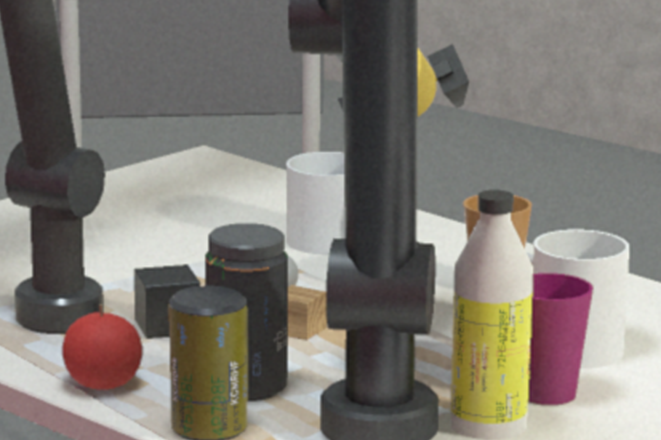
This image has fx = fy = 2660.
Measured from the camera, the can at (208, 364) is 224 cm away.
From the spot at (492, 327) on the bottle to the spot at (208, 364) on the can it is 24 cm.
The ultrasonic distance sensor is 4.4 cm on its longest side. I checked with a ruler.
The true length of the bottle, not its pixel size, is 22 cm.
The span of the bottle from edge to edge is 7 cm.
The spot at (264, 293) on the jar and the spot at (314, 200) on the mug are 42 cm apart.
